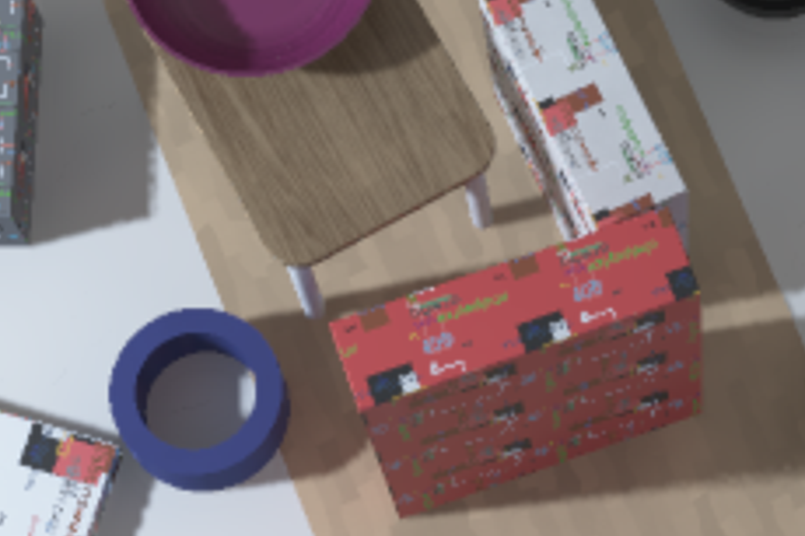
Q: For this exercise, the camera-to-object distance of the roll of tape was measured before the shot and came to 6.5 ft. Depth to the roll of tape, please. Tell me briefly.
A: From what you told me, 6.5 ft.
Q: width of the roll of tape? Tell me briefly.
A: 0.3 ft wide.
